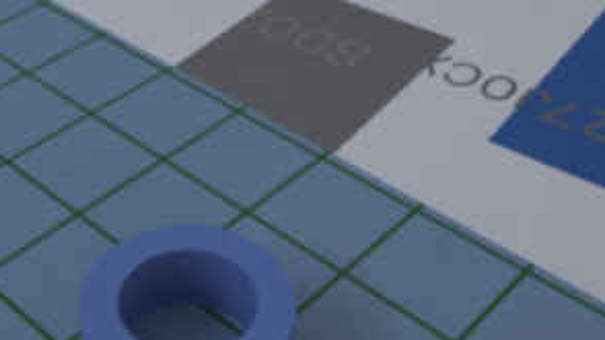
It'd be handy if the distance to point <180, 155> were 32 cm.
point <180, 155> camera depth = 28.4 cm
